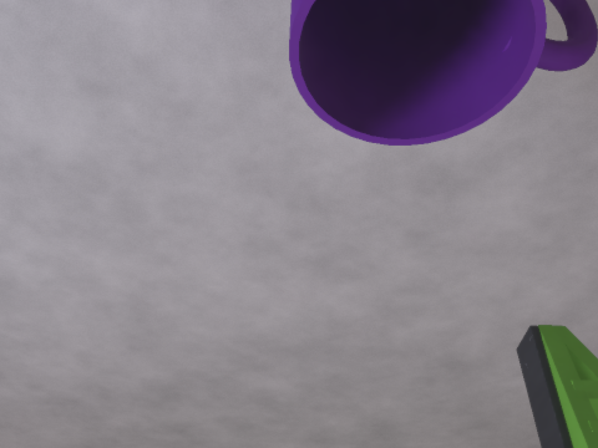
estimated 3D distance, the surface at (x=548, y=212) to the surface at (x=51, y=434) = 21 inches
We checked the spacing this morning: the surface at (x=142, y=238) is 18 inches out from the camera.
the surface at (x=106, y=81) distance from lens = 14 inches
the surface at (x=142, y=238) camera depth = 18 inches
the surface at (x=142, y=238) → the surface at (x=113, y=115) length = 4 inches
